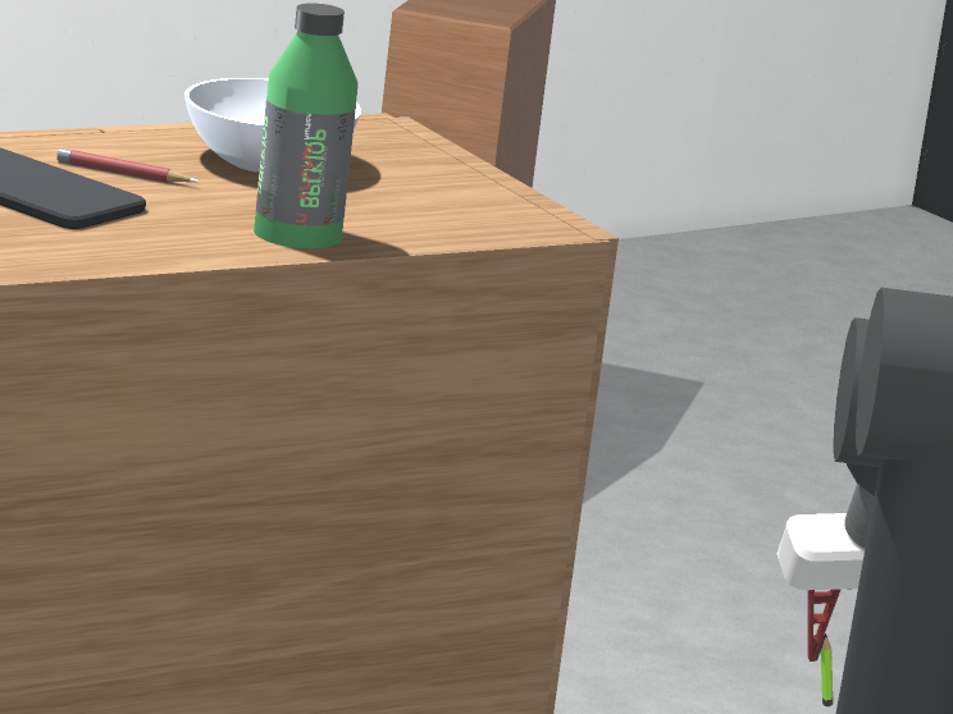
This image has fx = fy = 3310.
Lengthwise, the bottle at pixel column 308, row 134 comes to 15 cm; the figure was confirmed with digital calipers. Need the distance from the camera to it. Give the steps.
True size = 15.0 cm, as given
Endpoints: (296, 247), (320, 4)
Size in the image = sqrt((320 - 296)**2 + (247 - 4)**2) = 244 px
Distance from the camera = focal length * true size / size in the image = 3310 * 15.0 / 244 = 203.5 cm
